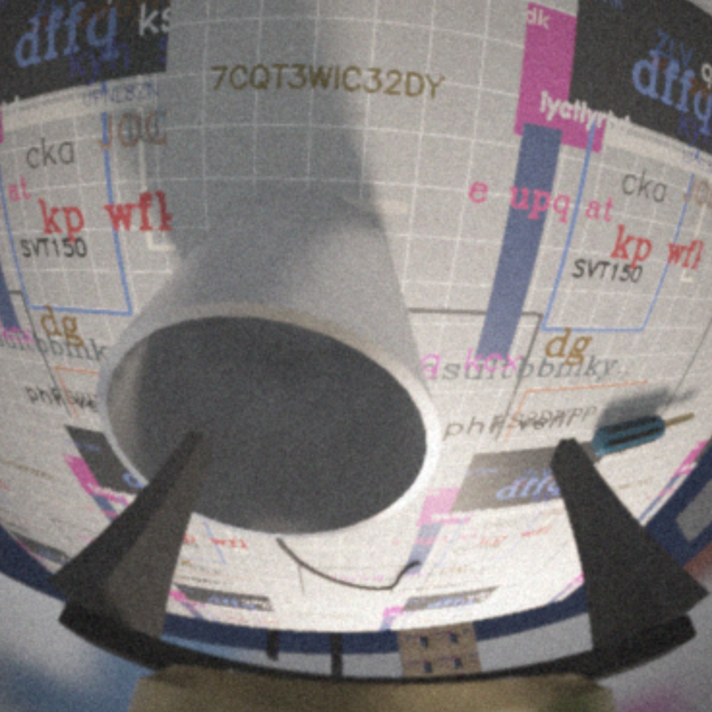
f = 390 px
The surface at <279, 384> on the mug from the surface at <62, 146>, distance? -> 15.2cm
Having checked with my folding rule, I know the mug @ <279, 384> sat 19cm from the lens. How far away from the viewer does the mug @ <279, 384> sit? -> 19cm
